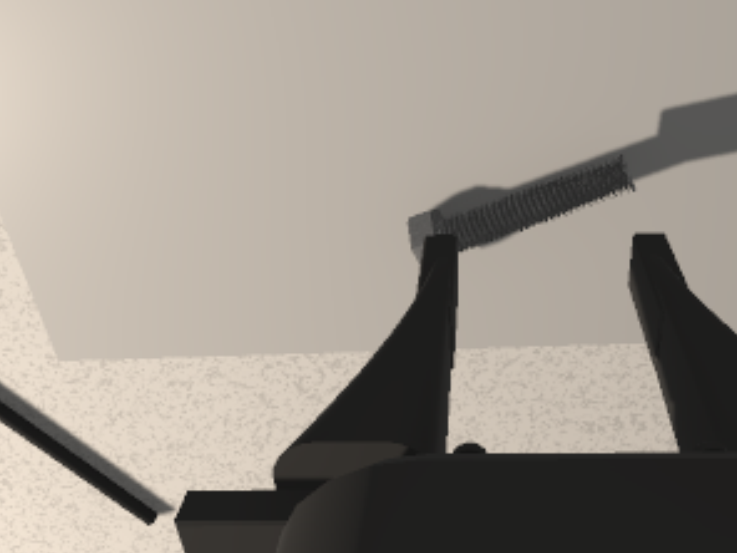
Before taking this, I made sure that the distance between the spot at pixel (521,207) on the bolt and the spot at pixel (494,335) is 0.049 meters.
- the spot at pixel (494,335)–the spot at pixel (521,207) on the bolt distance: 0.049 meters
